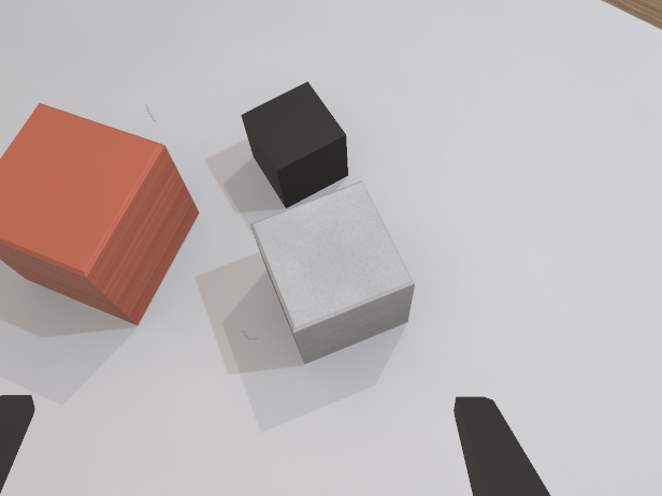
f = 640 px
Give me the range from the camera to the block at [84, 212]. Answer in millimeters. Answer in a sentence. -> Measured from the camera, the block at [84, 212] is 205 mm away.
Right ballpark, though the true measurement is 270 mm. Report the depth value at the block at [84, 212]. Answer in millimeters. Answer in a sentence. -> The z-distance from the camera to the block at [84, 212] is 270 mm.
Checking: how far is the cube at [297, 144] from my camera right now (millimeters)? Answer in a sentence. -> The cube at [297, 144] is at a depth of 314 mm.
